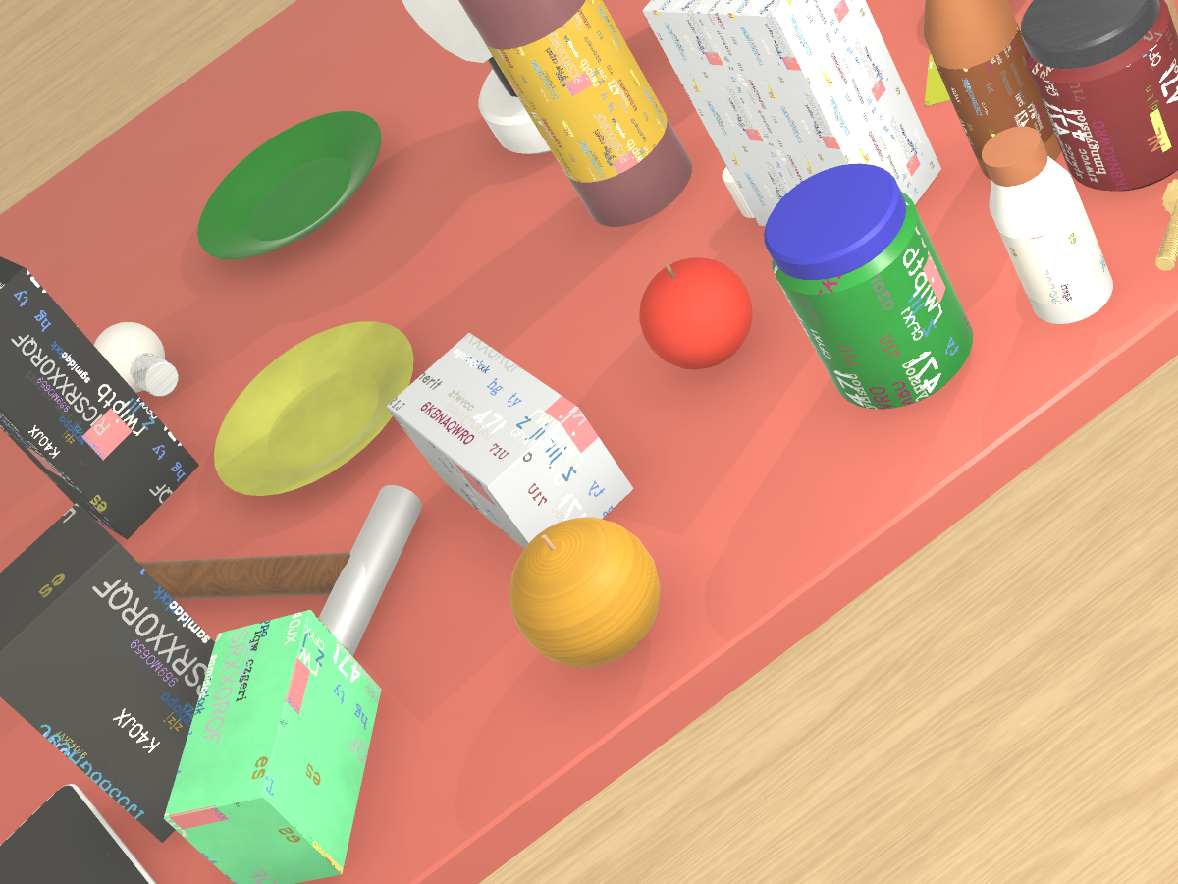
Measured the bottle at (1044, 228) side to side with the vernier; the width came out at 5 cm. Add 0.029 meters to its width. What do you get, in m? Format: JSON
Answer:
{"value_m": 0.079}
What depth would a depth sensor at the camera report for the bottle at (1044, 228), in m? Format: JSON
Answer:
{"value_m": 1.143}
